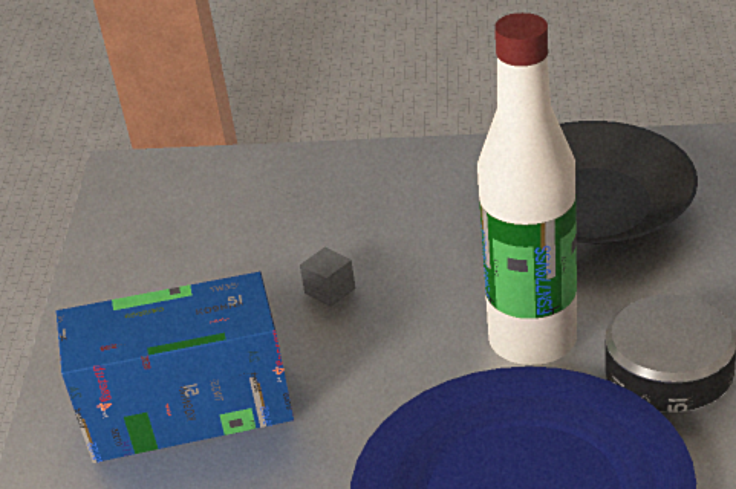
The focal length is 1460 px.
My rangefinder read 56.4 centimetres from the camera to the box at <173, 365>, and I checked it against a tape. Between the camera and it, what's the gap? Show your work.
Depth = 56.4 cm (as stated)
Answer: 56.4 cm
